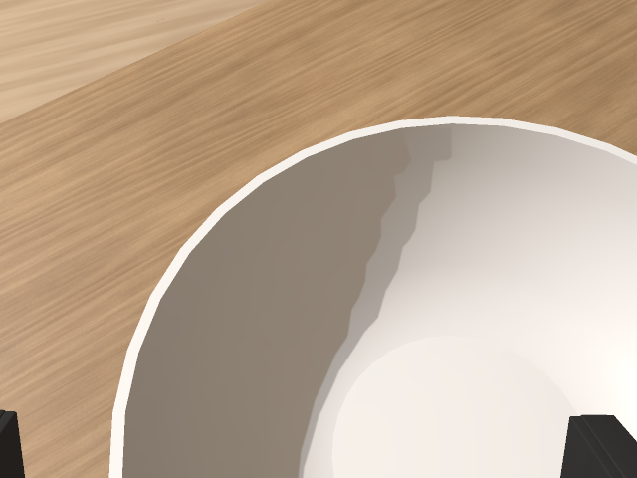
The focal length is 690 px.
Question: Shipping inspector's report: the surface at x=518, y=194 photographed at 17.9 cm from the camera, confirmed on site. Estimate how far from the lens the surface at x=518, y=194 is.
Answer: 17.9 cm.

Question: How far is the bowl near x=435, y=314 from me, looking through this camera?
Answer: 18.4 cm.

